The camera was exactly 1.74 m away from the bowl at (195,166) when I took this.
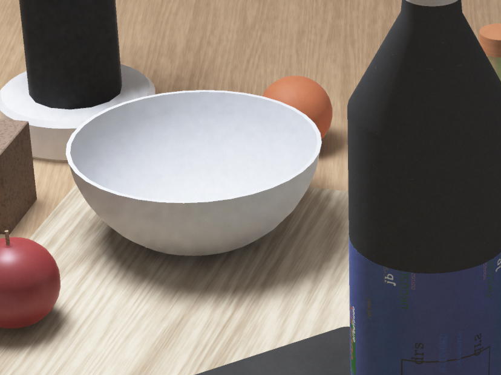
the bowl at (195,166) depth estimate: 1.74 m
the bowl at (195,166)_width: 0.21 m
